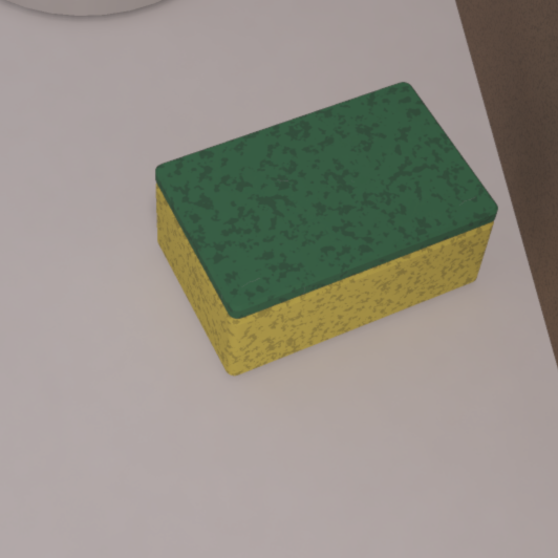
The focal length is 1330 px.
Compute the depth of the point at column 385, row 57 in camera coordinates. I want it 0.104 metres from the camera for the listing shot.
roughly 0.468 metres
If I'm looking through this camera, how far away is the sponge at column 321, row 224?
roughly 0.378 metres
